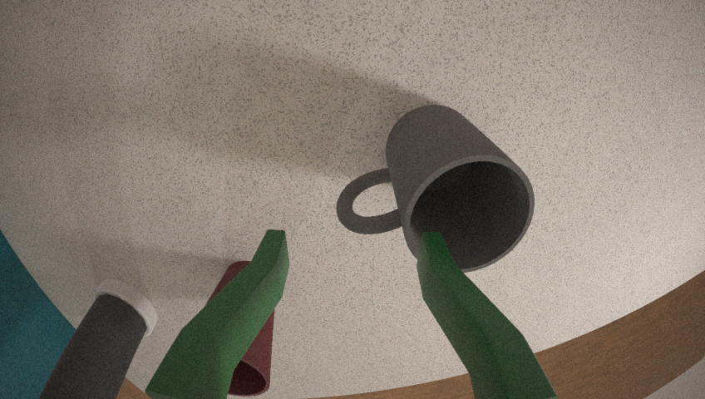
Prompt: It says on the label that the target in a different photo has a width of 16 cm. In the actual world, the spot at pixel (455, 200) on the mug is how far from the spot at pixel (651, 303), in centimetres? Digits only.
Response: 224.2

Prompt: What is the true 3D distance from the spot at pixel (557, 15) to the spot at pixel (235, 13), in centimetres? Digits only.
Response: 23

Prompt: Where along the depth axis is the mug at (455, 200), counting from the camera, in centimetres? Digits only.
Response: 22.7

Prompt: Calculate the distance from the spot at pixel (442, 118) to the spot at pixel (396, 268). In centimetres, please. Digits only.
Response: 15.5

